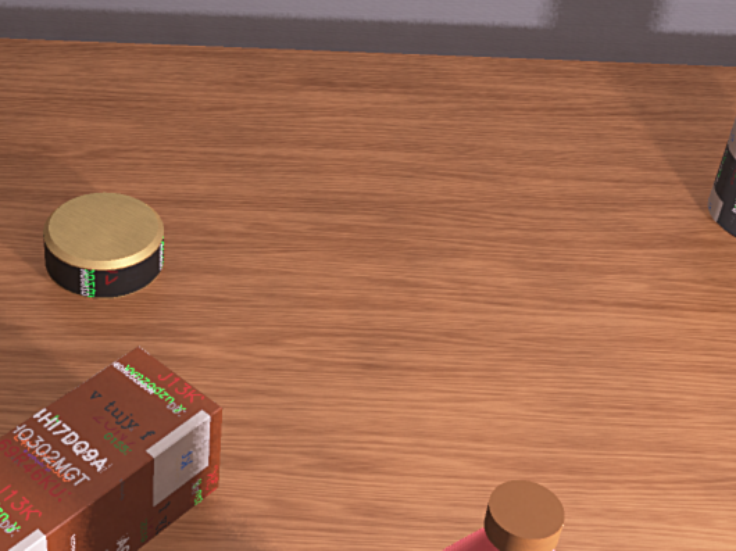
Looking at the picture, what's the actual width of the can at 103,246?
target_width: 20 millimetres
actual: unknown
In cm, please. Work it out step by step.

Distance ≈ 91.5 cm
Edges: (45, 246), (163, 246)
Apparent size = 163 - 45 = 118 px
Focal length ≈ 1320 px
True size = distance * apparent size / focal length = 91.5 * 118 / 1320 = 8.2 cm
